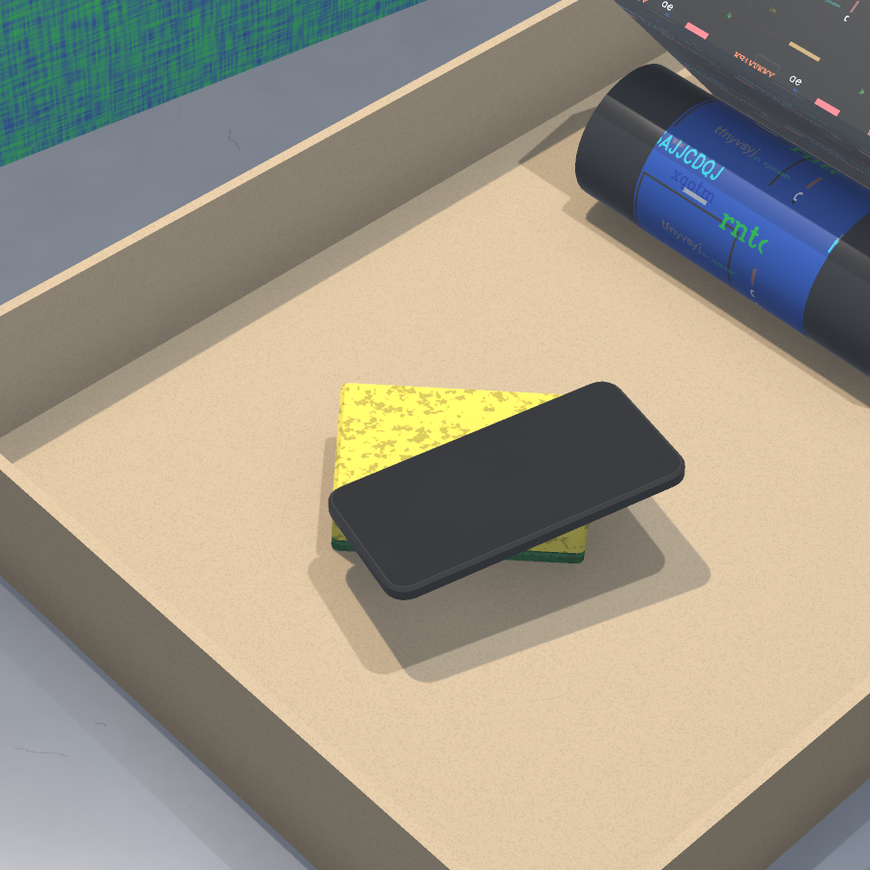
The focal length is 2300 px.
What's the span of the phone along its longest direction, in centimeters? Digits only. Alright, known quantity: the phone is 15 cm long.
15
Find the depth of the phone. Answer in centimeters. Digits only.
101.4
